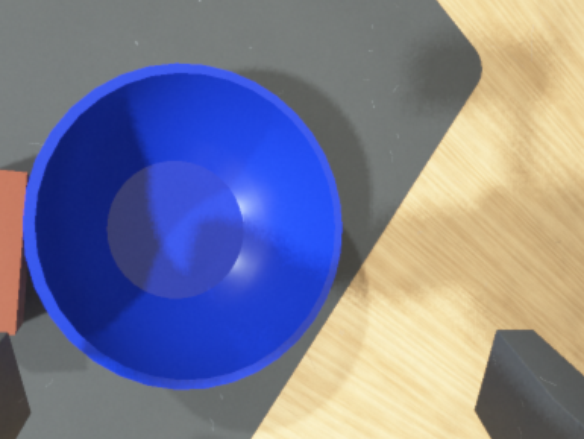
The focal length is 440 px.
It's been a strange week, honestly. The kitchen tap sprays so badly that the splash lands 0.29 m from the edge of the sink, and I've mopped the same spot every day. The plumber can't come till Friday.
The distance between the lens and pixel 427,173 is 0.24 m.
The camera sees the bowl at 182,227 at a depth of 0.17 m.
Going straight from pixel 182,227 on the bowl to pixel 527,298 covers 0.21 m.
